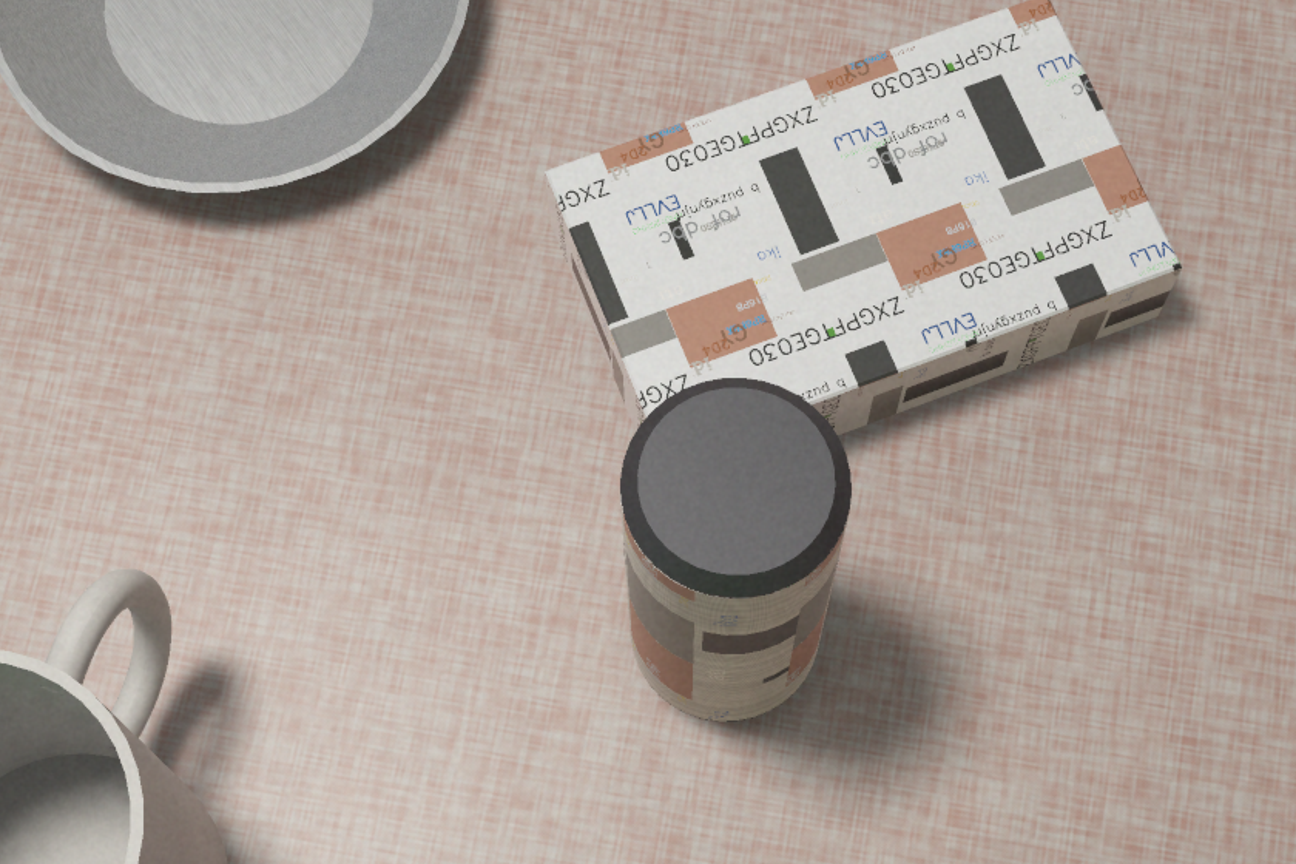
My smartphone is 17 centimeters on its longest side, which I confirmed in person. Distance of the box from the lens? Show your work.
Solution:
Physical span ≈ 15.9 cm
Edge pixels: (597, 336), (1124, 150)
Apparent span = √((1124 − 597)² + (336 − 150)²) = 559 px
Focal length ≈ 2320 px
Distance from the camera = focal length × physical span ÷ apparent span = 2320 × 15.9 ÷ 559 = 66.0 cm
